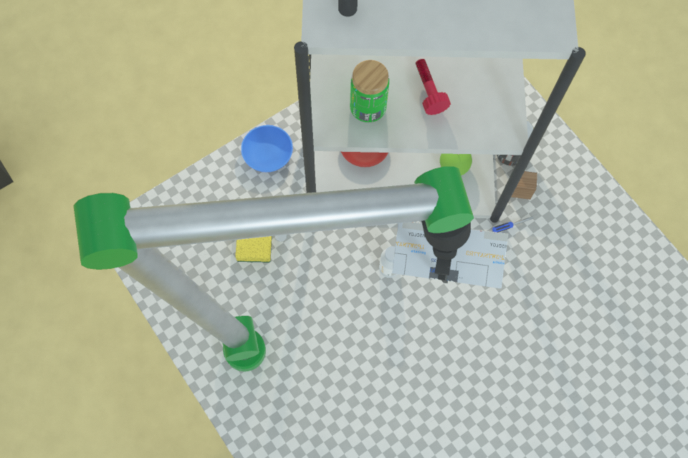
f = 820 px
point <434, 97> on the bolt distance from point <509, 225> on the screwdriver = 17 inches
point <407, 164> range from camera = 70.8 inches
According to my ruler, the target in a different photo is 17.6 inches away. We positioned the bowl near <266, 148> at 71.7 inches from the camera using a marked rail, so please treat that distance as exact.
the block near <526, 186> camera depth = 68.3 inches
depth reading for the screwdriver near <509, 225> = 69 inches
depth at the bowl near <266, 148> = 71.7 inches
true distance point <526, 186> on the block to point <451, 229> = 26.6 inches
